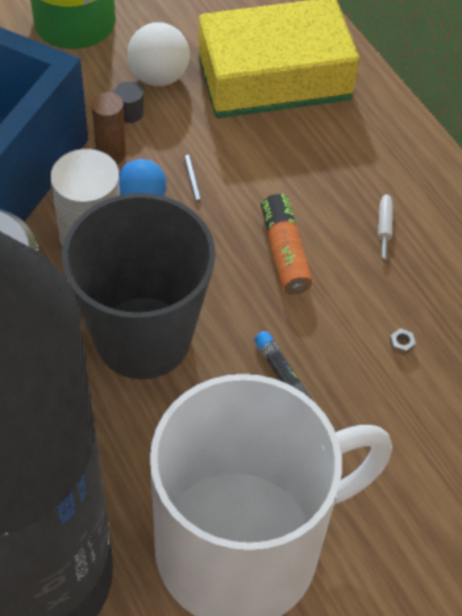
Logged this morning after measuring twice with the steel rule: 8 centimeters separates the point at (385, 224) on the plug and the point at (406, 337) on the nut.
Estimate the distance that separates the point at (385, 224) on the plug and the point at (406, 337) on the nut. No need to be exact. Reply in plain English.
In the real scene, the point at (385, 224) on the plug and the point at (406, 337) on the nut are separated by 8 centimeters, point to point.
